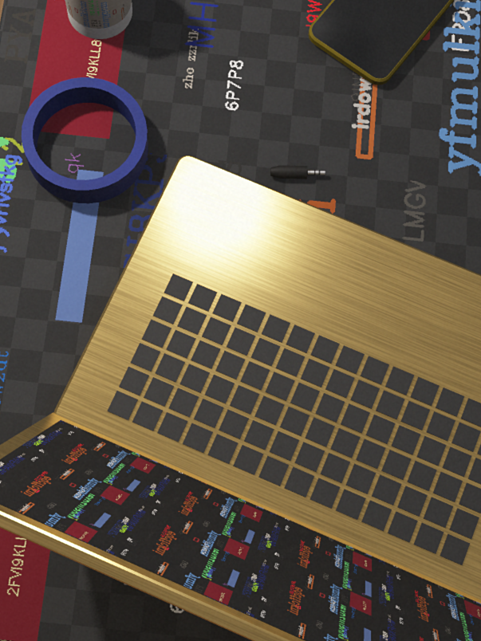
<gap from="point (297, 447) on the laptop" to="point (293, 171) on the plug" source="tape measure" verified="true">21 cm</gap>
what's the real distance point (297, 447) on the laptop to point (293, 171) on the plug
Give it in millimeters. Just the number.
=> 210
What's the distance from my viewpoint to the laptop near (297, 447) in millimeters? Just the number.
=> 758
